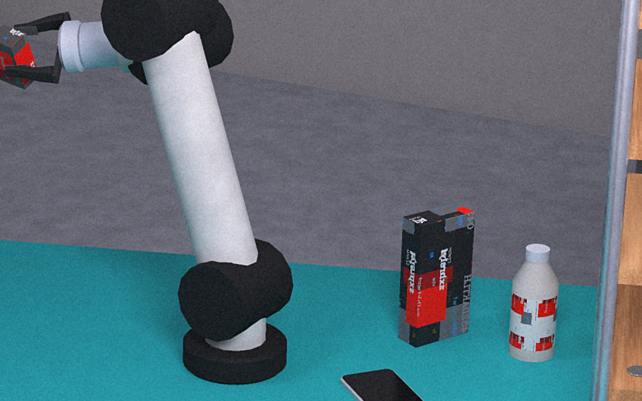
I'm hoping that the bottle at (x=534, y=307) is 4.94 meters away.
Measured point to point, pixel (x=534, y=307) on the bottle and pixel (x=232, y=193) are 0.41 meters apart.
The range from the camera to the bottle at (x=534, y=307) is 2.78 meters.
